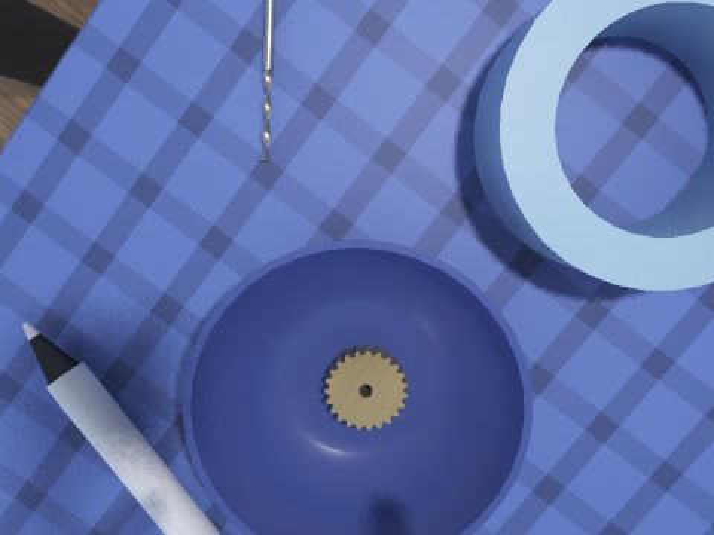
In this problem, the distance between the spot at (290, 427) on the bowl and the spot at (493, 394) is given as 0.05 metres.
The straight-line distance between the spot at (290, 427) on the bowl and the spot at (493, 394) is 0.05 metres.
